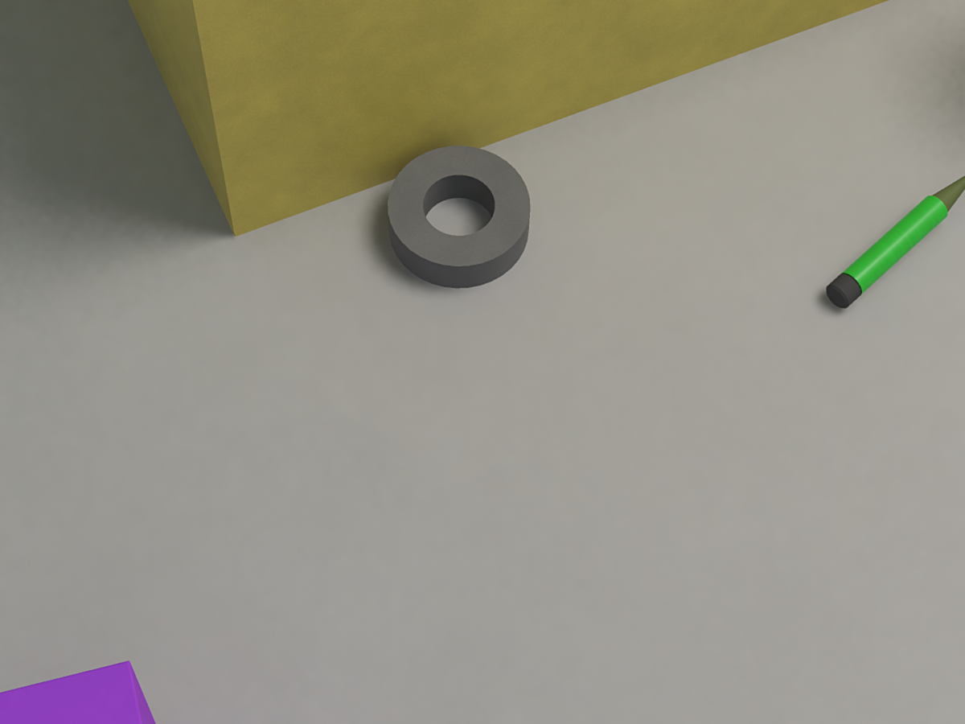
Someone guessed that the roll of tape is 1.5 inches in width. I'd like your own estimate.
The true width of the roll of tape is 2.4 inches.
